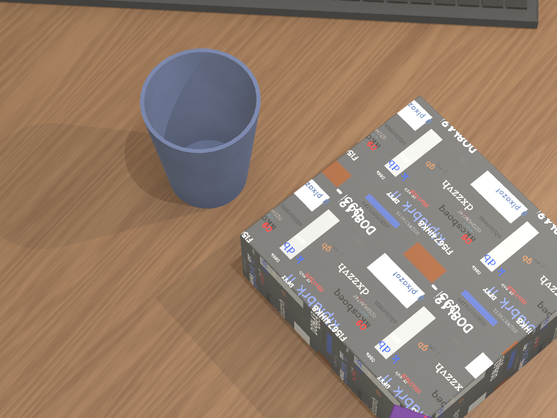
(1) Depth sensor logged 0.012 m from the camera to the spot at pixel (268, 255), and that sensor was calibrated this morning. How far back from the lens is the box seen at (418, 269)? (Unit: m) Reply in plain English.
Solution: Roughly 1.27 m from the viewpoint.
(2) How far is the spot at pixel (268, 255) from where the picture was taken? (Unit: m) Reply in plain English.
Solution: I think there's been a mix-up: it looks like 1.27 m, not 0.012 m.
